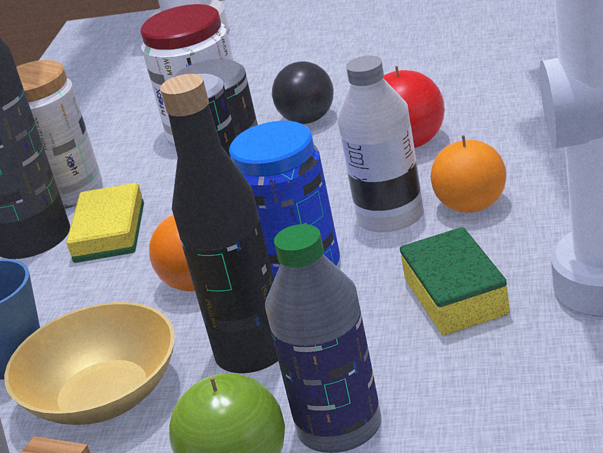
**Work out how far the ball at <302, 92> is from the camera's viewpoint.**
119.5 cm.

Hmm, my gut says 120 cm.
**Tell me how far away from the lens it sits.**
119.5 cm.

